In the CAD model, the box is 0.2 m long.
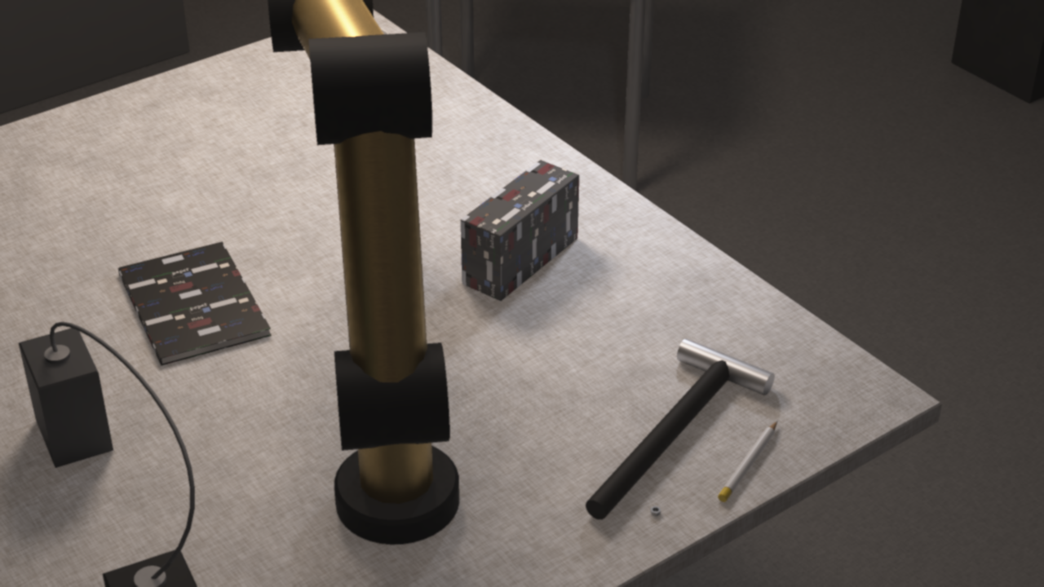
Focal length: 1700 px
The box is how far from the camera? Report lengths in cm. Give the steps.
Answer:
Real span = 20.0 cm (as stated)
Opposite edges: (462, 275), (578, 180)
Span in pixels = sqrt((578 - 462)^2 + (275 - 180)^2) = 150 px
Depth = focal length * real span / span in pixels = 1700 * 20.0 / 150 = 226.7 cm
